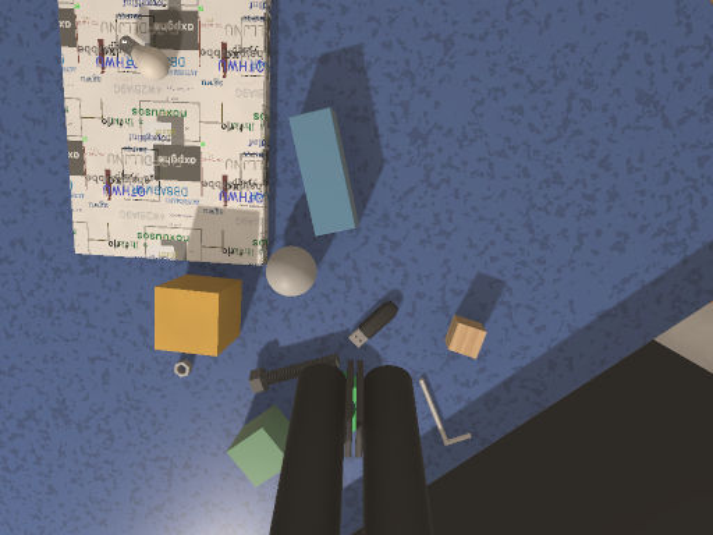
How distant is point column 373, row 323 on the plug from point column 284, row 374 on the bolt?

It comes to 0.09 m.

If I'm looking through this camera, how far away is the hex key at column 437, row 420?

Somewhere near 0.37 m.

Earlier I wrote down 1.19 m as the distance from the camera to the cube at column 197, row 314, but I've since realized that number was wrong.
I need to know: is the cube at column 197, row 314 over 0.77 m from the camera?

no

